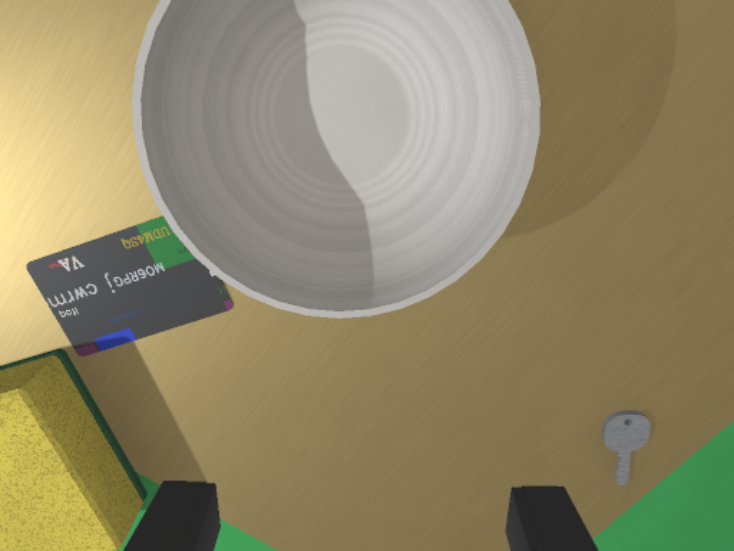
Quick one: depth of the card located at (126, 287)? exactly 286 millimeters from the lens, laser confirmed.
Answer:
I'll go with the given 286 millimeters.
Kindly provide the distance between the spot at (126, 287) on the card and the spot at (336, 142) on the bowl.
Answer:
Straight line: 125 millimeters.
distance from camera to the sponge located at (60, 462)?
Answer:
That's 277 millimeters.
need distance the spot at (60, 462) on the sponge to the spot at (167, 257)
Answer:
It comes to 108 millimeters.
